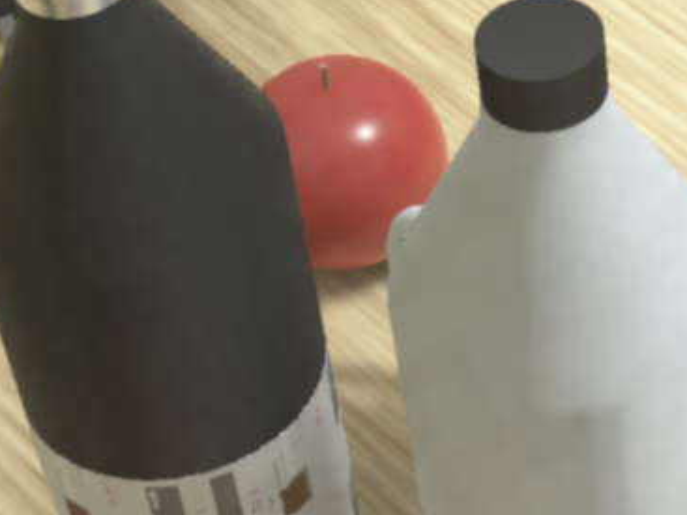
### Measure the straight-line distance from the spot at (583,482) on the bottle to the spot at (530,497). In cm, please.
1.5 centimeters.

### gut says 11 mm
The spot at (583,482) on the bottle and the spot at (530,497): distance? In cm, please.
1.5 centimeters.

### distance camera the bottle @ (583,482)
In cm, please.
66.2 centimeters.

